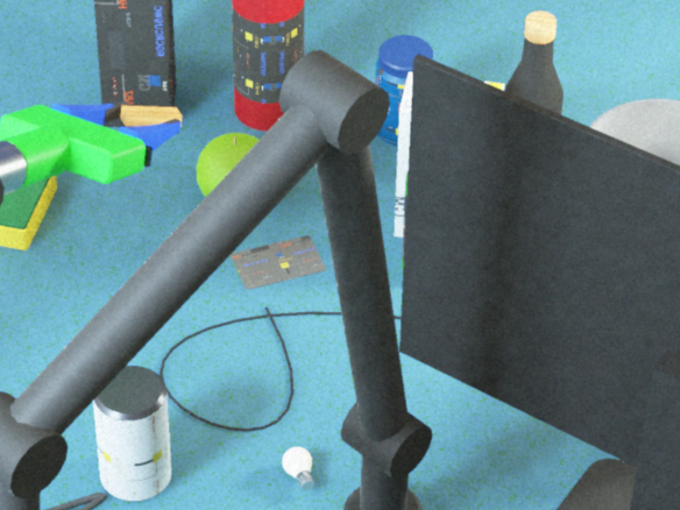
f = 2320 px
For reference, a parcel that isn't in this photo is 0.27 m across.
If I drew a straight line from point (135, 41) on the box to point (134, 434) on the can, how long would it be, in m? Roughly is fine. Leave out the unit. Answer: 0.5
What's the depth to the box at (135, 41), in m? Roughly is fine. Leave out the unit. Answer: 2.4
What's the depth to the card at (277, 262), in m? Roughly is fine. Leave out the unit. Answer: 2.4
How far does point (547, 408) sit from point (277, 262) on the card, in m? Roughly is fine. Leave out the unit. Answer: 0.4
